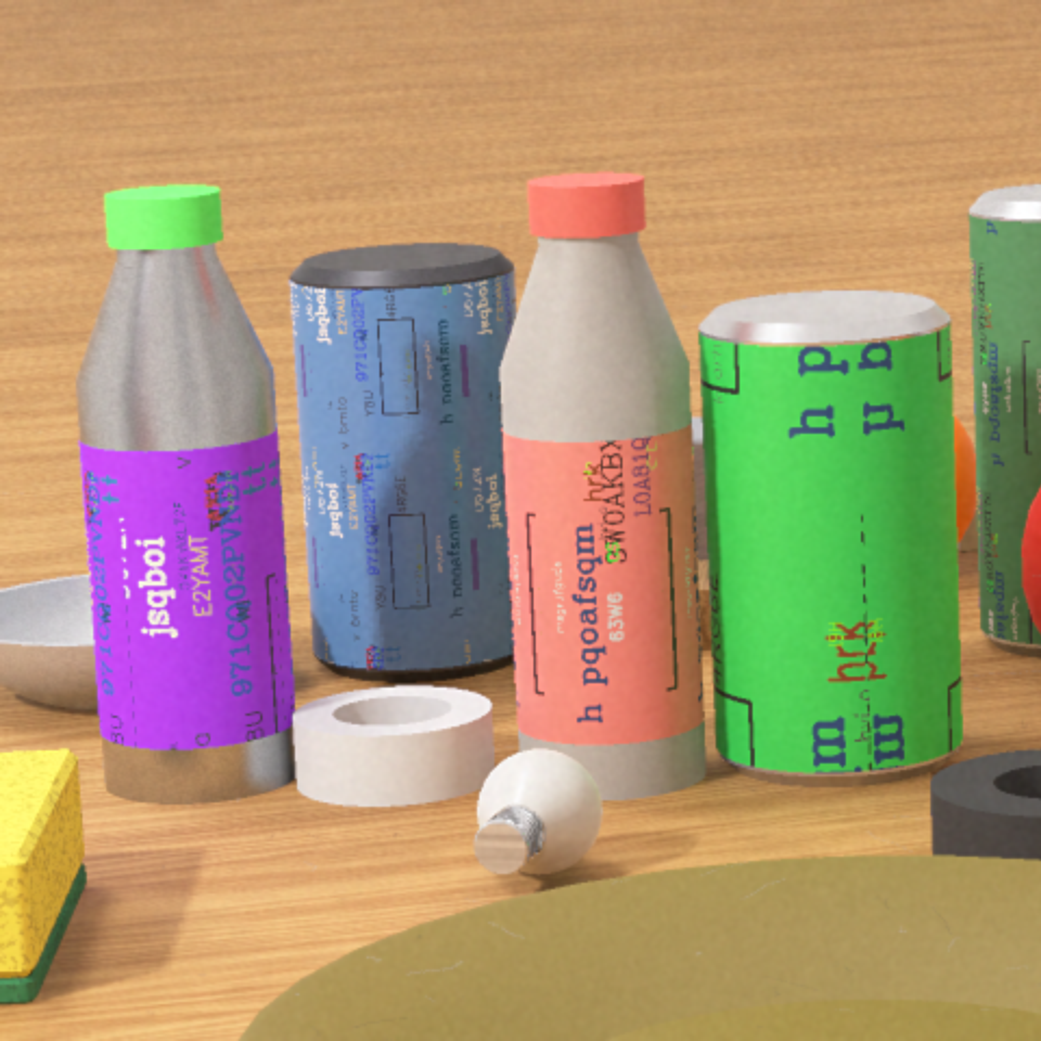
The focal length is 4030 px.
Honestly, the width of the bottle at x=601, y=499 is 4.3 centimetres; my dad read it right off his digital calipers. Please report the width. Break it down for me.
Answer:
Actual span: about 4.3 cm (your figure)
No estimate is needed, so the answer is 4.3 cm.
